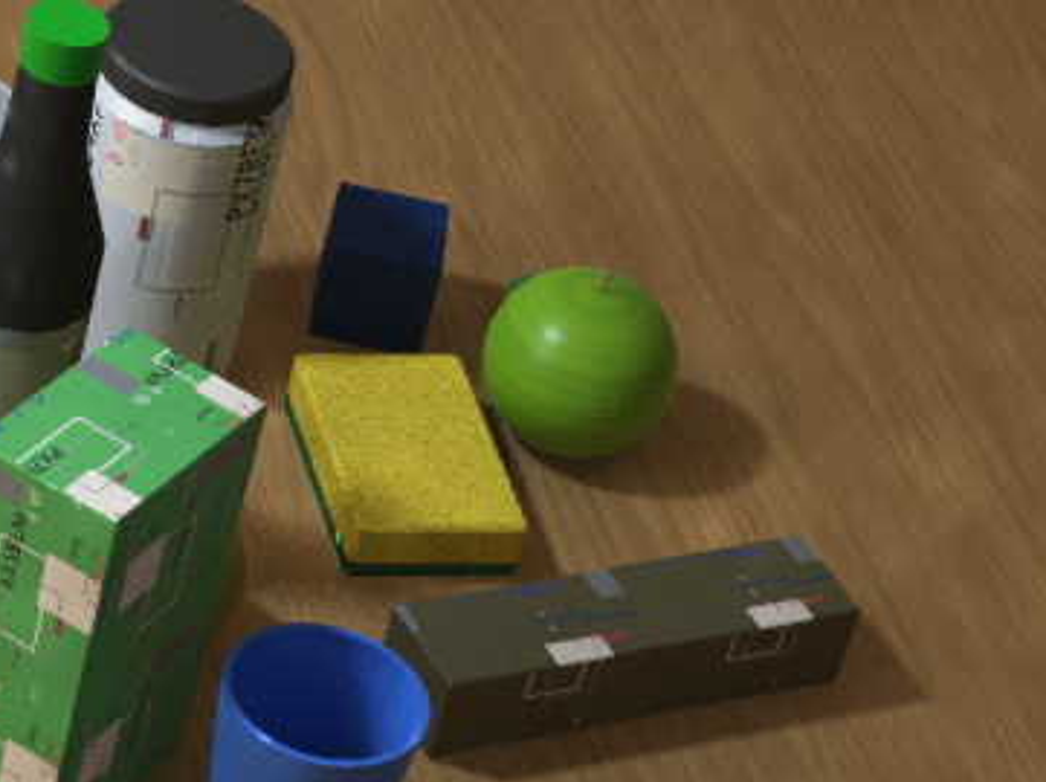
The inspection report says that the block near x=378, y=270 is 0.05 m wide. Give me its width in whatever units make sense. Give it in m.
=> 0.05 m.
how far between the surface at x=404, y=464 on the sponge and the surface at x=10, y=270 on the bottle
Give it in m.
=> 0.22 m.
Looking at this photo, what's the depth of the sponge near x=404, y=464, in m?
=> 1.82 m.
